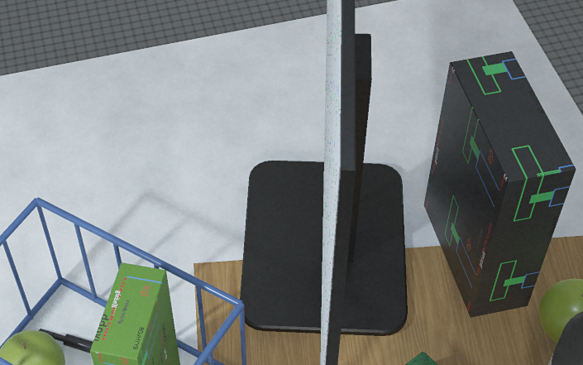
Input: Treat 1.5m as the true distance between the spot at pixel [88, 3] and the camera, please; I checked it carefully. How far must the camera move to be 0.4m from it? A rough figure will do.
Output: That comes to 1.1m.
